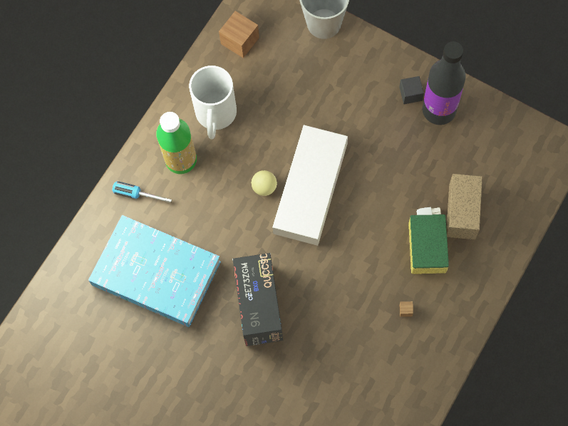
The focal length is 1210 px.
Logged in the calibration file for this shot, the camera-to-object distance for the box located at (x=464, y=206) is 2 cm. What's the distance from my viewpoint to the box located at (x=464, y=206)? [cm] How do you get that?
2 cm can't be right, so I'll go by the picture.
True span: about 5.2 cm
Endpoints: (448, 205), (479, 207)
Apparent span = sqrt((479 - 448)^2 + (207 - 205)^2) = 31 px
Distance from the camera = focal length * true span / apparent span = 1210 * 5.2 / 31 = 203.0 cm
